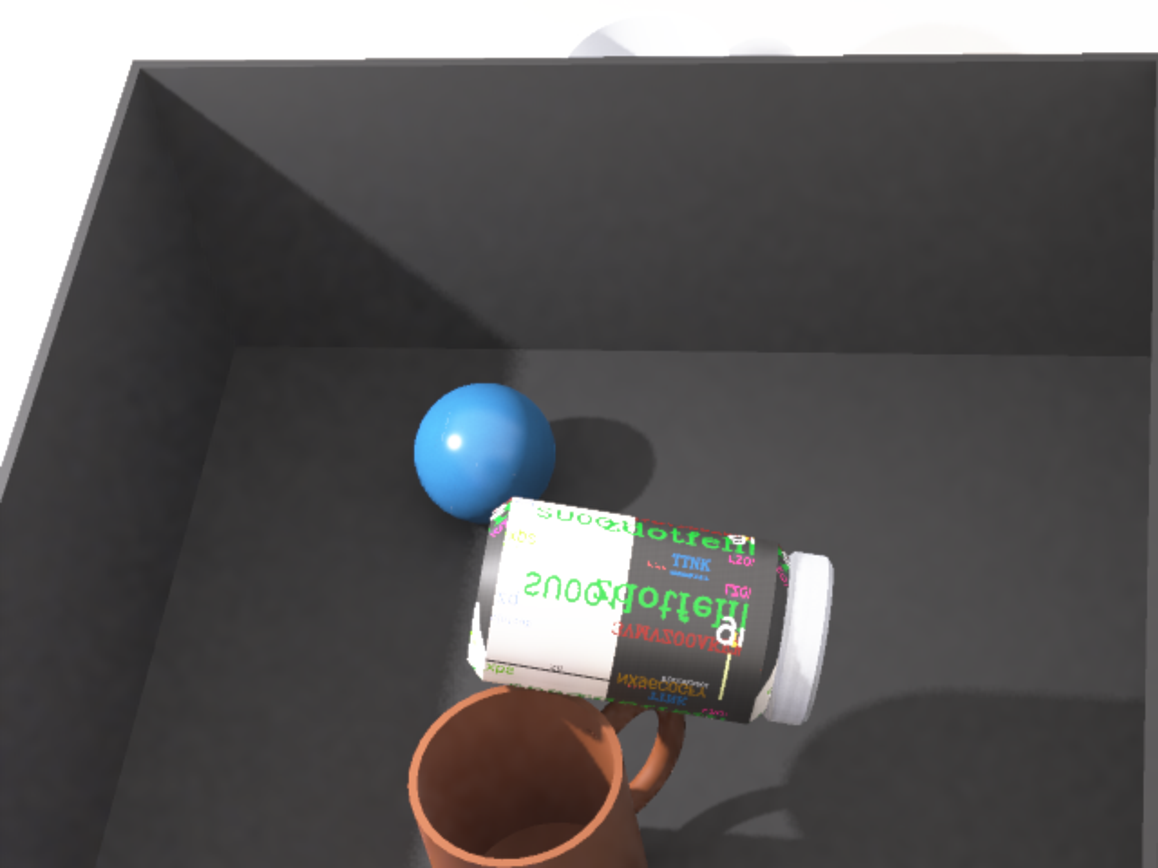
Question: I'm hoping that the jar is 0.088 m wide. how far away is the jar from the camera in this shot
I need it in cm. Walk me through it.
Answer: Actual size ≈ 6.3 cm
Edge pixels: (637, 706), (667, 524)
Apparent size = sqrt((667 - 637)^2 + (706 - 524)^2) = 184 px
Focal length ≈ 2960 px
Distance from the camera = focal length * actual size / apparent size = 2960 * 6.3 / 184 = 101.3 cm
